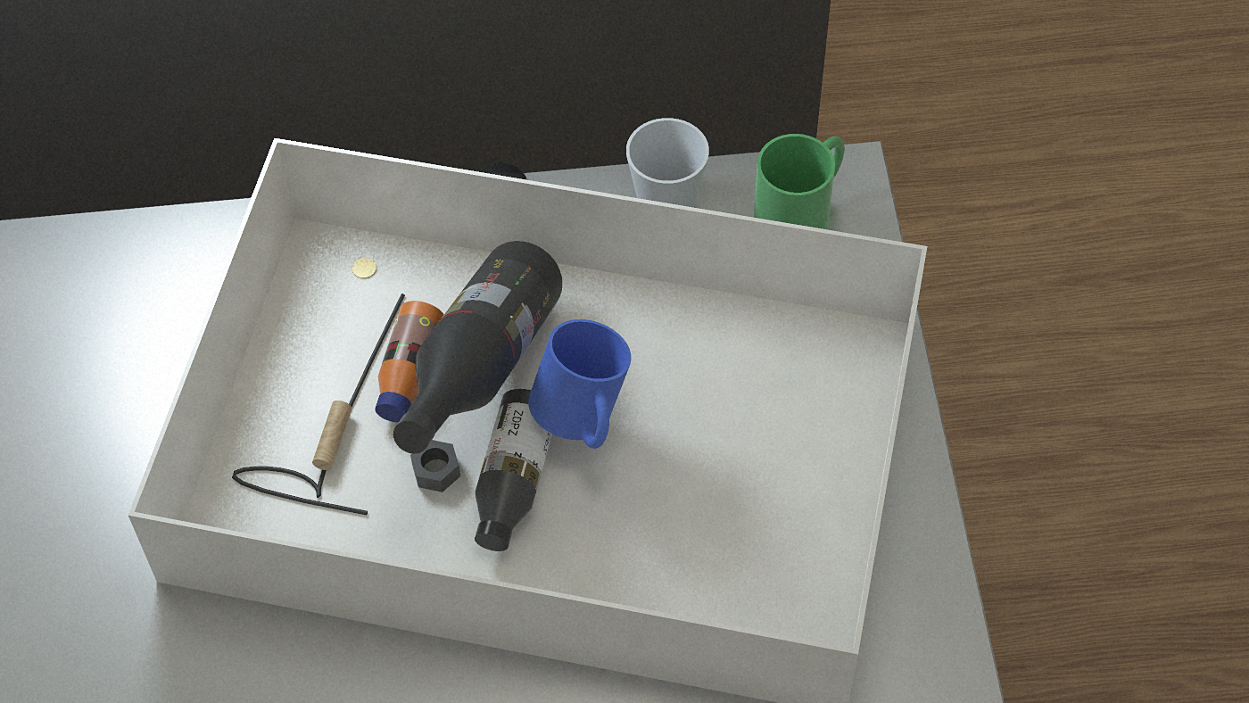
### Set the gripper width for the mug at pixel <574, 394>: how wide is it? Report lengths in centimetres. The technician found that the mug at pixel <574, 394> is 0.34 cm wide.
That 0.34 cm doesn't fit this picture. I'd estimate 7 cm.

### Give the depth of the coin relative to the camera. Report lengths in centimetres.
200 cm

